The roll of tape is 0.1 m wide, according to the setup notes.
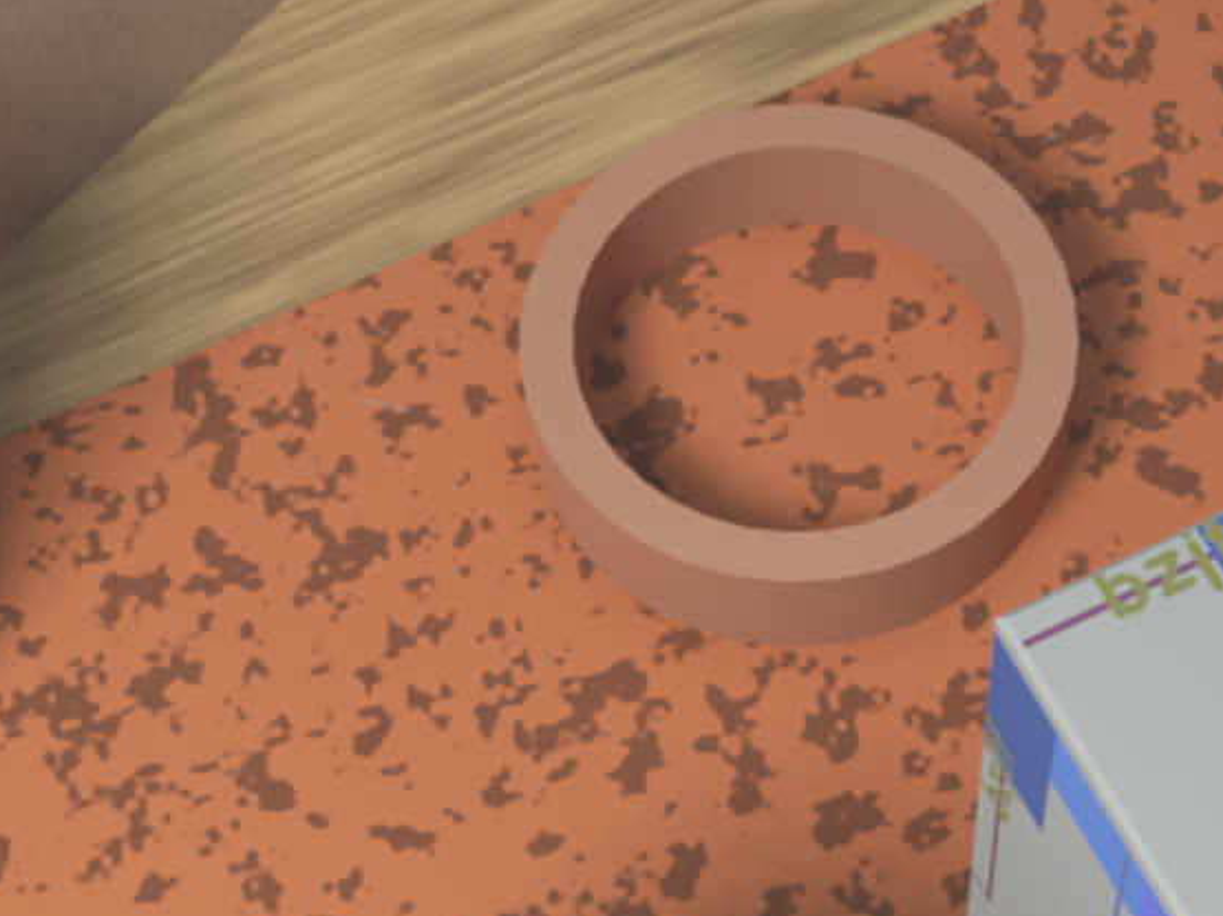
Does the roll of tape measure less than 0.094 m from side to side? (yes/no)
No
